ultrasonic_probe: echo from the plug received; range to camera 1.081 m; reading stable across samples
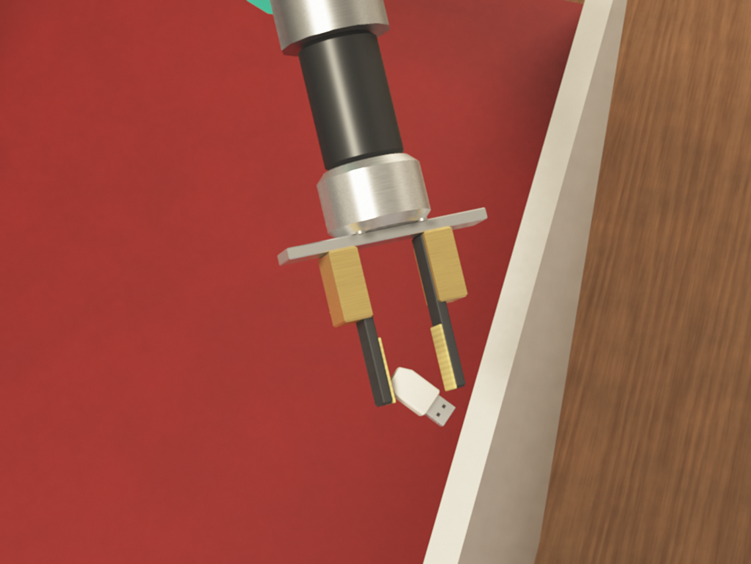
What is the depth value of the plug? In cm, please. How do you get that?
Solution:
Distance ≈ 108.1 cm (your figure)
Answer: 108.1 cm
